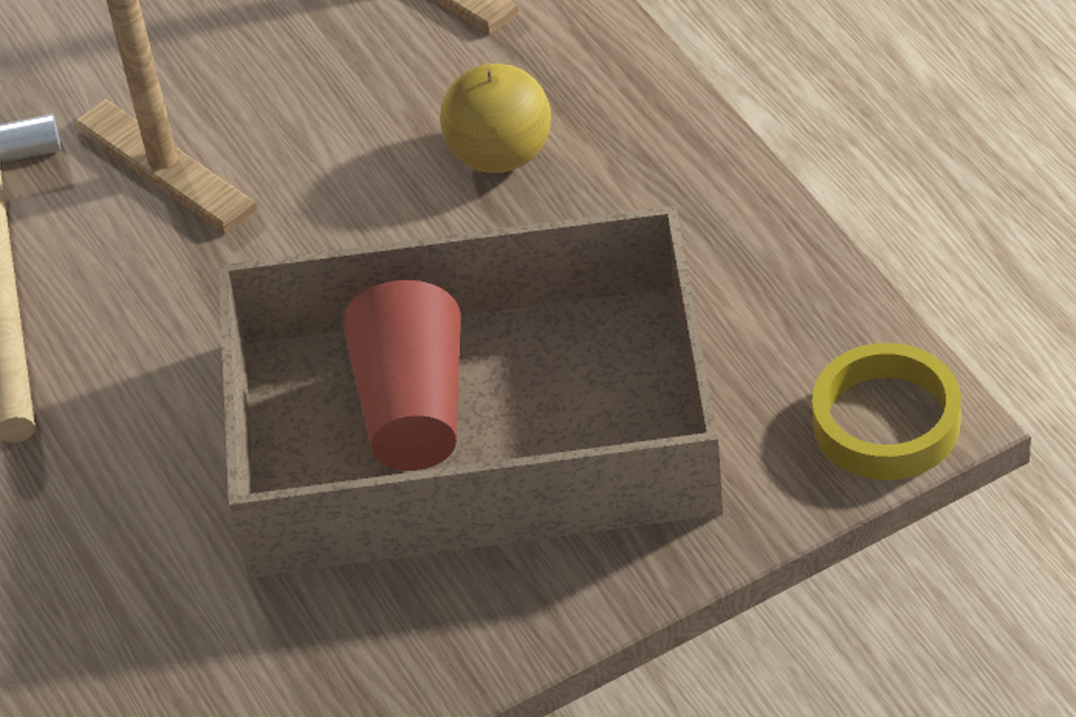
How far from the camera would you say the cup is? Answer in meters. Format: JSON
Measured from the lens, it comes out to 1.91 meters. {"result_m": 1.91}
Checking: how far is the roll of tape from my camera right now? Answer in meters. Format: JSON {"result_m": 1.91}
